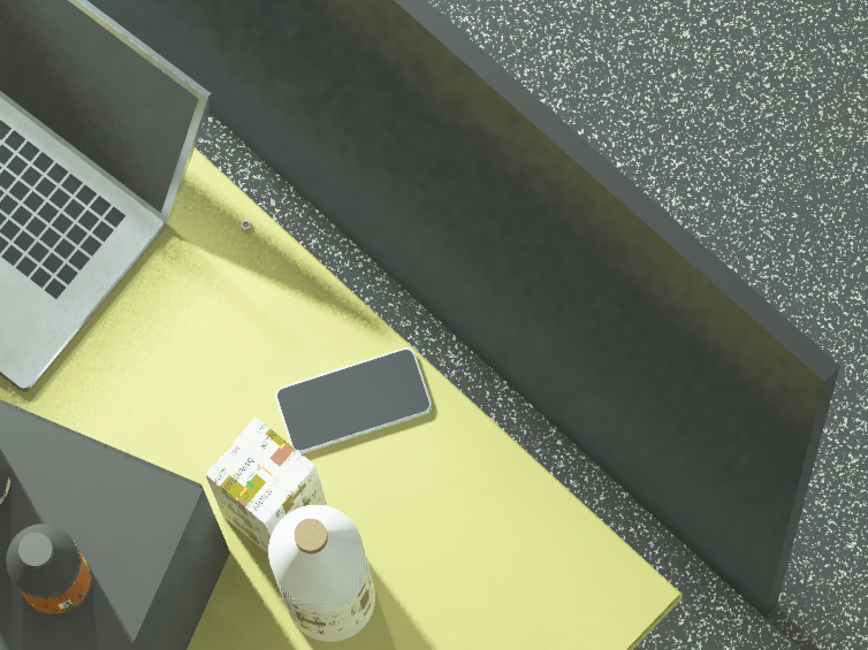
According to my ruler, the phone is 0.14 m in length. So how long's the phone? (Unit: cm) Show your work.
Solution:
Real size ≈ 14.0 cm (as stated)
No estimate is needed, so the answer is 14.0 cm.
